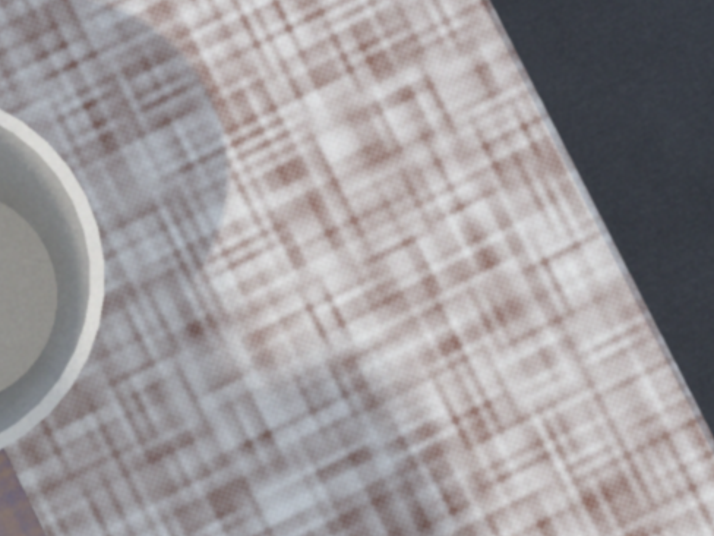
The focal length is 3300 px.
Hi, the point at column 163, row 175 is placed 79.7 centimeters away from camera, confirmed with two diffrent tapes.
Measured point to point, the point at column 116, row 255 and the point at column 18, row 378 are 3.8 centimeters apart.
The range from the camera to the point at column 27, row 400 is 72.8 centimeters.
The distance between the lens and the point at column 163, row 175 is 79.7 centimeters.
